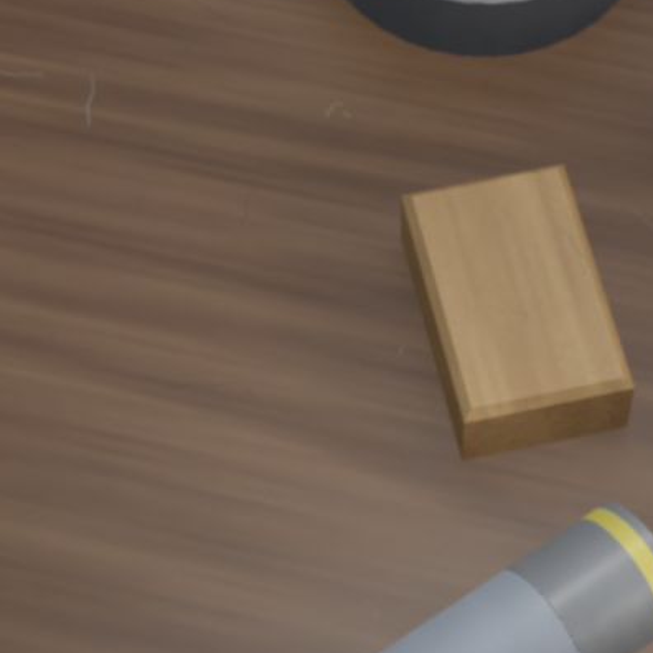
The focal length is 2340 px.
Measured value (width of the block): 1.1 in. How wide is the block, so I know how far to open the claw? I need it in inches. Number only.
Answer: 1.1
